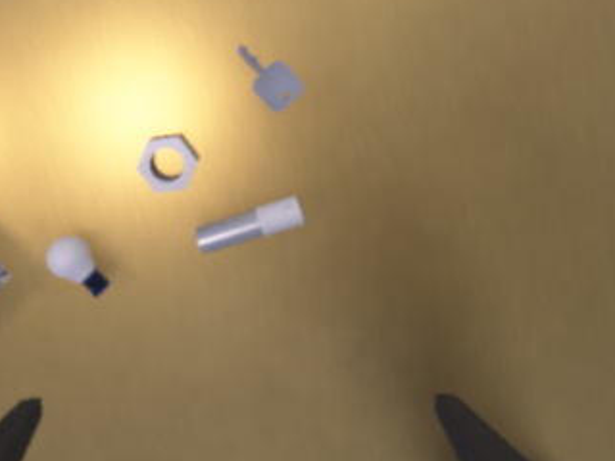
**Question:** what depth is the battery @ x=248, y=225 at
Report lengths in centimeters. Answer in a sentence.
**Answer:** The distance between the lens and the battery @ x=248, y=225 is 29.5 cm.

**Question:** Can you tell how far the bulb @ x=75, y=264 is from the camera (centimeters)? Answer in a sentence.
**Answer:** Along the camera's viewing axis, the bulb @ x=75, y=264 is 28.4 cm out.

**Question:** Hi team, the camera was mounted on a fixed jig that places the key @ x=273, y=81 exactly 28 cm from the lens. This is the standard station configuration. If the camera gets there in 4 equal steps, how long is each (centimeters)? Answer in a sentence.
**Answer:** Going by the figure you gave, it's 7 cm.

